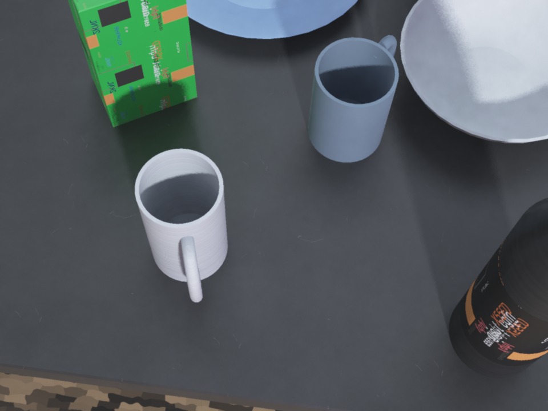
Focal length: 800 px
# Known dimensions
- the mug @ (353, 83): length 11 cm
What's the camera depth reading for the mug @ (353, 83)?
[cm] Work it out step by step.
Physical size = 11.0 cm (from the question)
Opposite edges: (345, 162), (360, 38)
Size in pixels = sqrt((360 - 345)^2 + (162 - 38)^2) = 125 px
Distance from the camera = focal length * physical size / size in pixels = 800 * 11.0 / 125 = 70.4 cm
